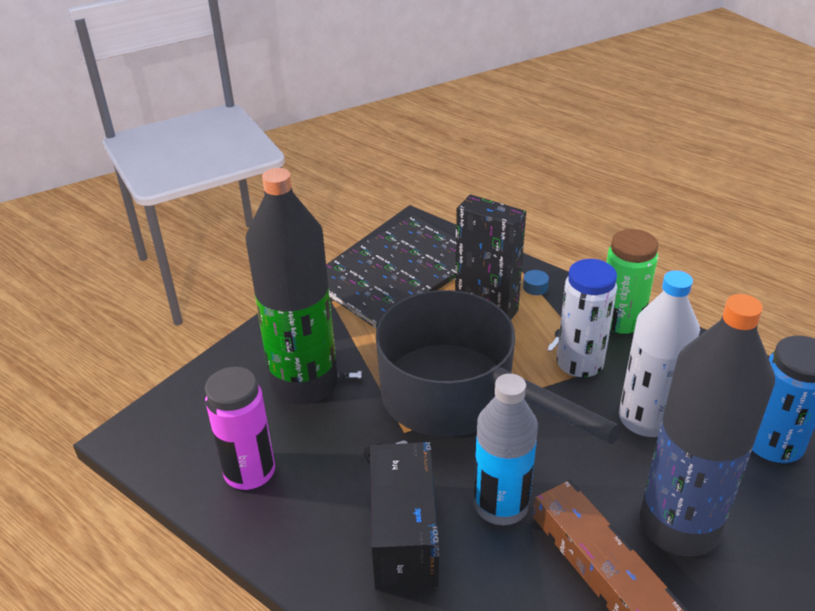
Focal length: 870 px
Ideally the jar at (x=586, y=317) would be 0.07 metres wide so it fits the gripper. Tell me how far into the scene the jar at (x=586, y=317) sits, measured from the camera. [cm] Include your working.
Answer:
Real span ≈ 5.9 cm
Edge pixels: (562, 314), (610, 321)
Span in pixels = √((610 - 562)² + (321 - 314)²) = 49 px
Depth = focal length × real span / span in pixels = 870 × 5.9 / 49 = 104.8 cm
